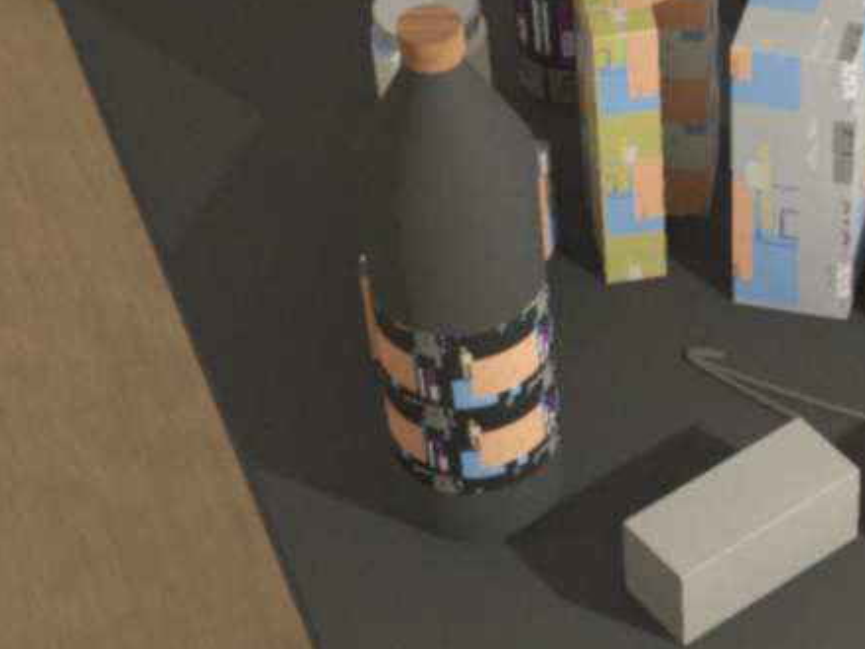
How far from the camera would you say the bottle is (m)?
approximately 1.27 metres
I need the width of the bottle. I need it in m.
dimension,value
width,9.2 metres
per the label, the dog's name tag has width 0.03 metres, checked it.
9.2 metres can't be right. It looks like about 0.09 metres.
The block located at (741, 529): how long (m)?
approximately 0.13 metres
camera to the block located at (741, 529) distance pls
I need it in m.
approximately 1.35 metres
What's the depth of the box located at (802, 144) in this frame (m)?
approximately 1.44 metres
